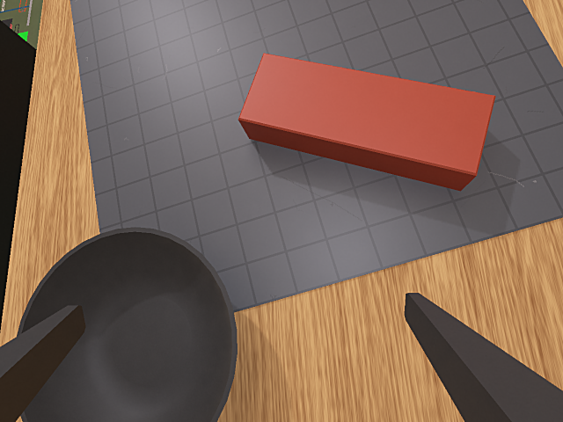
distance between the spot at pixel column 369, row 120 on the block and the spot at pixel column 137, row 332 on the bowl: 20.8 cm
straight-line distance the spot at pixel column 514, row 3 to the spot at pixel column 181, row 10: 26.2 cm
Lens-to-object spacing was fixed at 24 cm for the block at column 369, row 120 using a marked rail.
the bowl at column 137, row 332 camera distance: 26.2 cm
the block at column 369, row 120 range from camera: 24 cm
